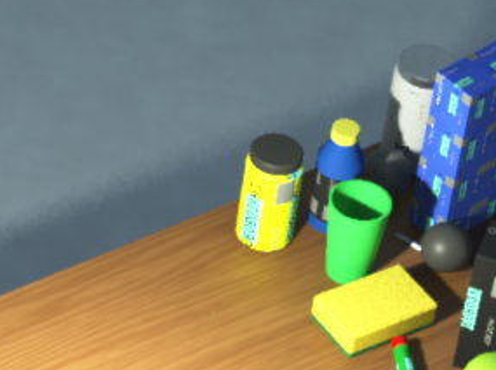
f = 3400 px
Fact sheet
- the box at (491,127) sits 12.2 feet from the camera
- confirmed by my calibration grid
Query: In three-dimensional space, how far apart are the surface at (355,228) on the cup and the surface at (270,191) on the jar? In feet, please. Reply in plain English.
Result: Straight line: 0.3 feet.
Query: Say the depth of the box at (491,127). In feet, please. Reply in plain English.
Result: The answer is 12.2 feet.
